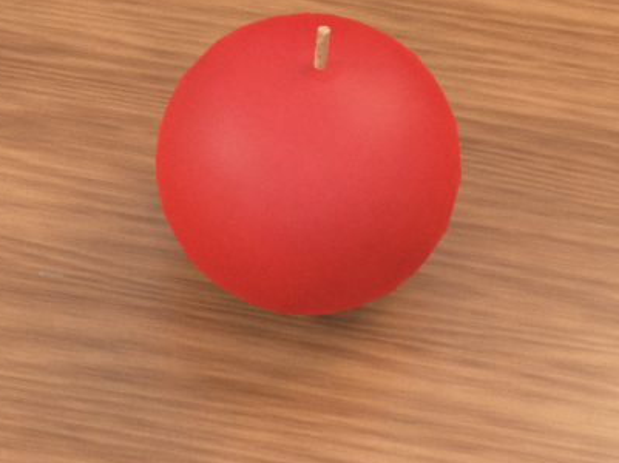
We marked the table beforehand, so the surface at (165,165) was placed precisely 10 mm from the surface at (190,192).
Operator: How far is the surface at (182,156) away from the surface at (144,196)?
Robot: 48 mm
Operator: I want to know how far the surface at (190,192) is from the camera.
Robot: 219 mm
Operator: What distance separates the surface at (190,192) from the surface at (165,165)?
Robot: 10 mm
